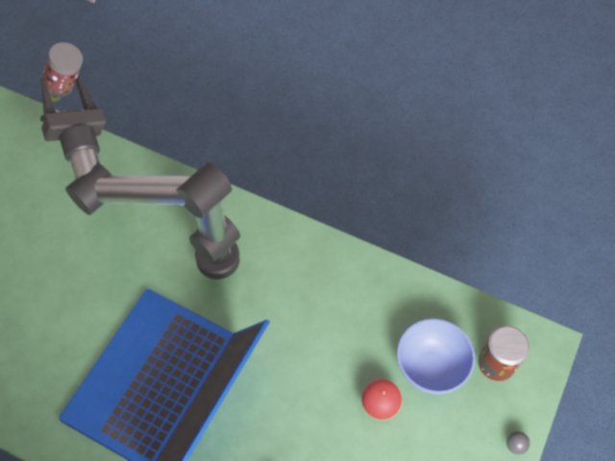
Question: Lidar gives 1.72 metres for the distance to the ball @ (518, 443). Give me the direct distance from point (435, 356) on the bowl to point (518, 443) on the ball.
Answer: 0.24 metres

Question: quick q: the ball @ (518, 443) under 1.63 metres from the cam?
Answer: no

